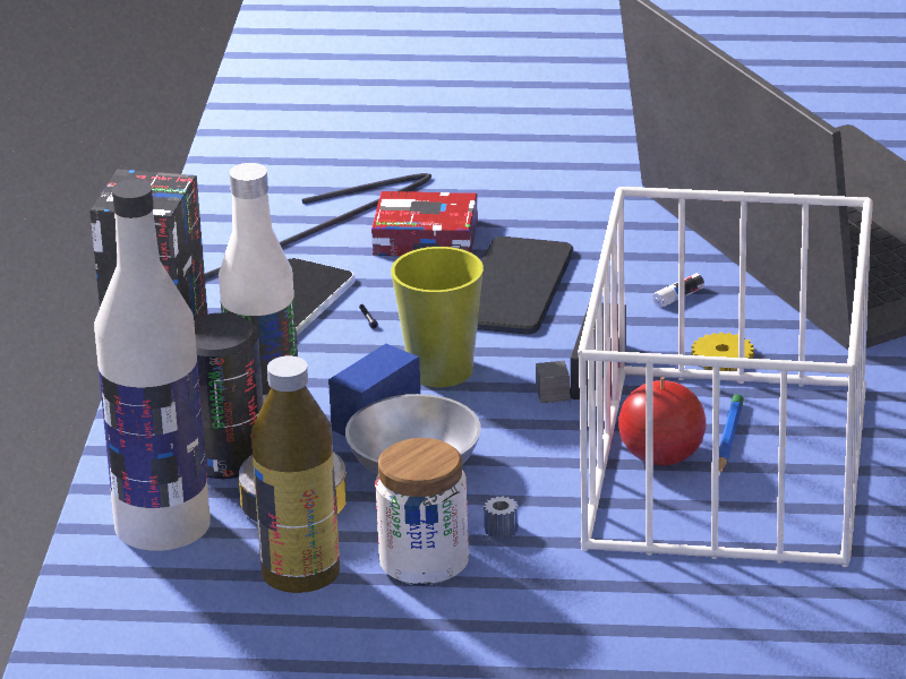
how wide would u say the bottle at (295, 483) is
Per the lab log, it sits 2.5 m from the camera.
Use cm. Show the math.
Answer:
Distance = 250.0 cm (from the question)
Opposite edges: (254, 477), (333, 472)
Apparent span = √((333 - 254)² + (477 - 472)²) = 79 px
Focal length ≈ 3300 px
Physical span = distance × apparent span / focal length = 250.0 × 79 / 3300 = 6.0 cm
